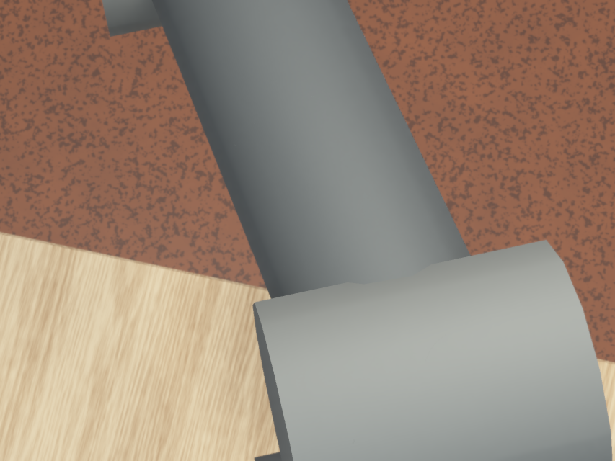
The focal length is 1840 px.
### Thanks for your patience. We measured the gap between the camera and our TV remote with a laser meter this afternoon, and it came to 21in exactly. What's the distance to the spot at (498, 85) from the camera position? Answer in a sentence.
The z-distance from the camera to the spot at (498, 85) is 76.1in.

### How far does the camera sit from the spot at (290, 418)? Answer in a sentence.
Relative to the camera, the spot at (290, 418) sits at a depth of 21.3in.

